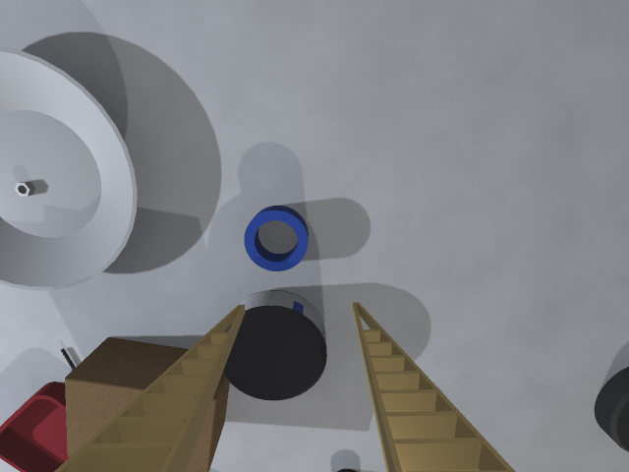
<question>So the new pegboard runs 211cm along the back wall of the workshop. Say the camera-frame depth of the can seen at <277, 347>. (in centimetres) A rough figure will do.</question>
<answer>It's roughly 25cm from the lens.</answer>
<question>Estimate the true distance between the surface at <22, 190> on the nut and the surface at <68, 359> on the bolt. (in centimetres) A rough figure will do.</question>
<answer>It comes to 15cm.</answer>
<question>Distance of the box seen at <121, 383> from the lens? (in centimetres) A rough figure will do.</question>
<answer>It's about 24cm away.</answer>
